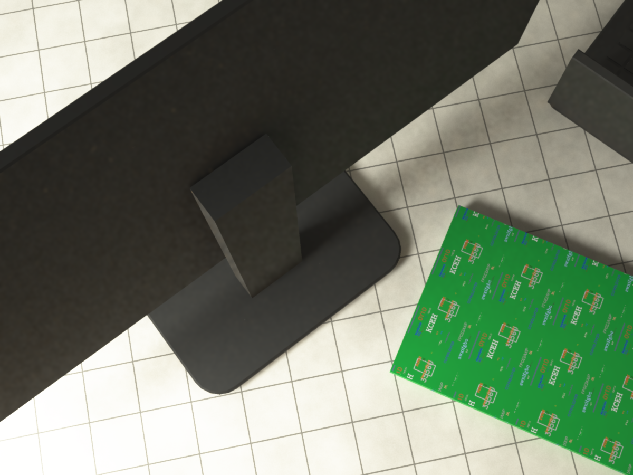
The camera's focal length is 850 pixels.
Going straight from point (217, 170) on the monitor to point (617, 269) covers 429 millimeters.
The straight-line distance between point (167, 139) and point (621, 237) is 498 millimeters.
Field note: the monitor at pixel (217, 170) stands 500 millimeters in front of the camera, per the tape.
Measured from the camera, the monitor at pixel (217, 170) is 500 millimeters away.
